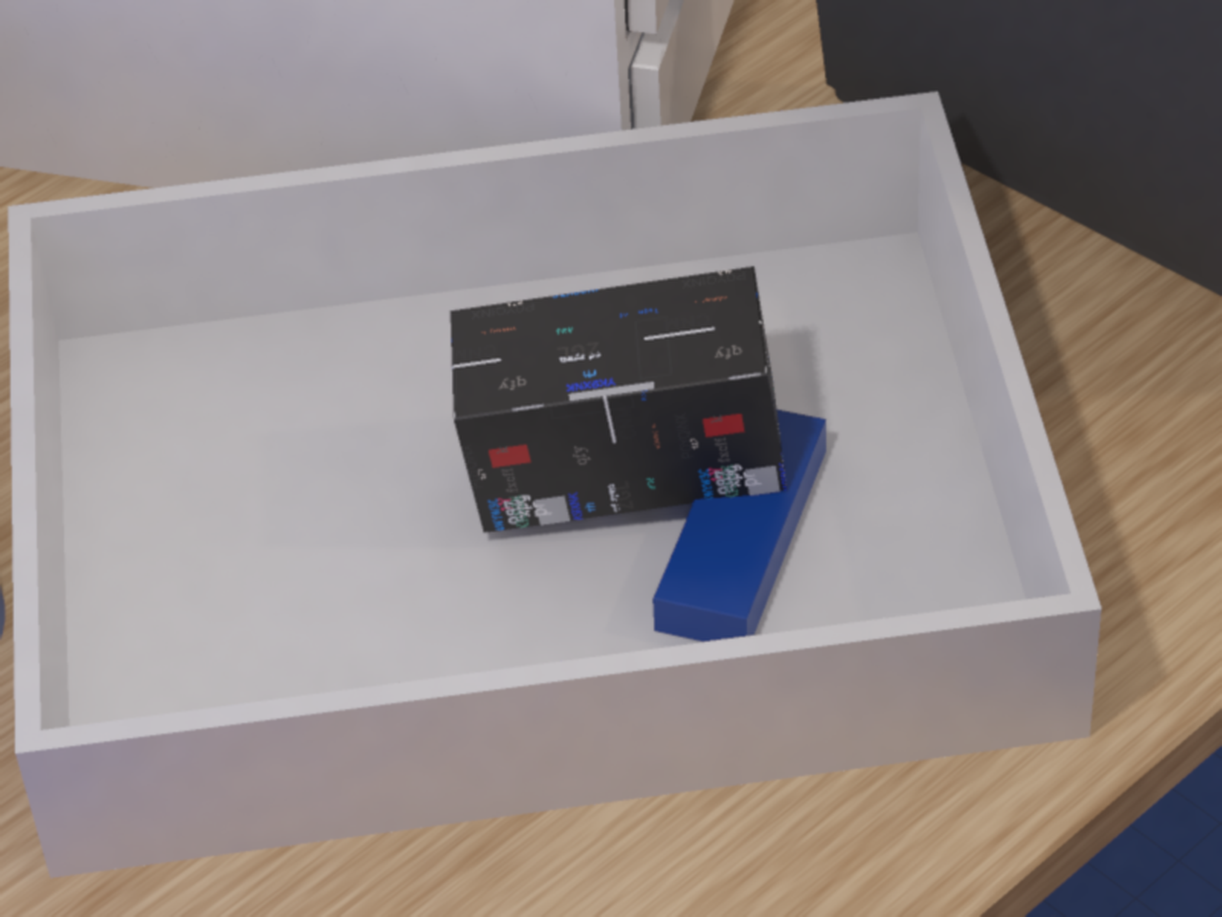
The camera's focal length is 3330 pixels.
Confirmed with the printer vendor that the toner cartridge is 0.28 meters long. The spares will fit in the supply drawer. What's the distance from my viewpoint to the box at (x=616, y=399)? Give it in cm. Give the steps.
Real span ≈ 12.6 cm
Edges: (454, 423), (771, 377)
Span in the image = √((771 - 454)² + (423 - 377)²) = 320 px
Distance from the camera = focal length × real span / span in the image = 3330 × 12.6 / 320 = 131.1 cm
